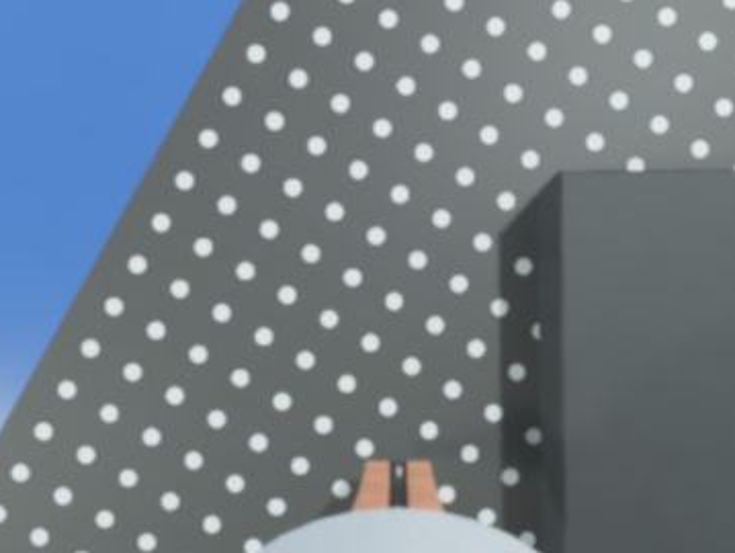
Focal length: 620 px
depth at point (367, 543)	0.072 m.
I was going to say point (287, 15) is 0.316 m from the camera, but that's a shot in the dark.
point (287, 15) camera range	0.19 m.
